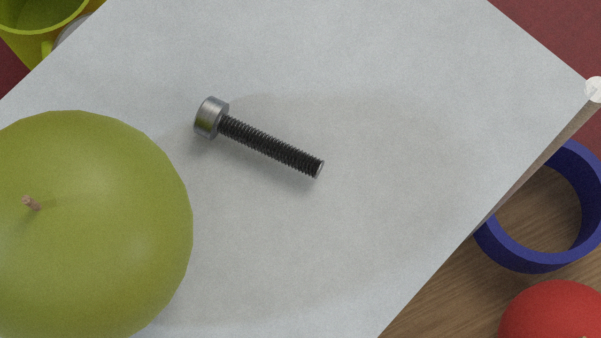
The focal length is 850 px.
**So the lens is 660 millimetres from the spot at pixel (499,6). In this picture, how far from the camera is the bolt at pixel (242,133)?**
310 millimetres

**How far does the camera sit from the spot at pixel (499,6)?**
660 millimetres

